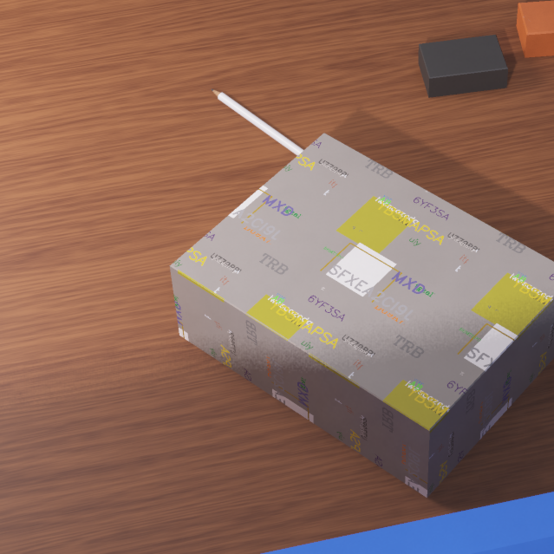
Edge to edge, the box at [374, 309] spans 26 centimeters.
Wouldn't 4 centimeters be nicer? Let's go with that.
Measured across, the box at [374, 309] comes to 26 centimeters.
